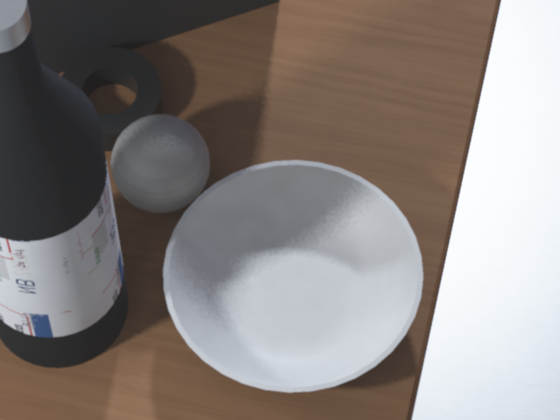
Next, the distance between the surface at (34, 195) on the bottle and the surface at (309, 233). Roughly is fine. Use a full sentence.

As the crow flies, the surface at (34, 195) on the bottle to the surface at (309, 233) is 24 centimeters.

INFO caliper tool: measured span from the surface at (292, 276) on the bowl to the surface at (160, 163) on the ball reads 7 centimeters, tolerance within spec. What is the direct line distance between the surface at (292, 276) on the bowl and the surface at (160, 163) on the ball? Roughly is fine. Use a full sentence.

From the surface at (292, 276) on the bowl to the surface at (160, 163) on the ball it is 7 centimeters.

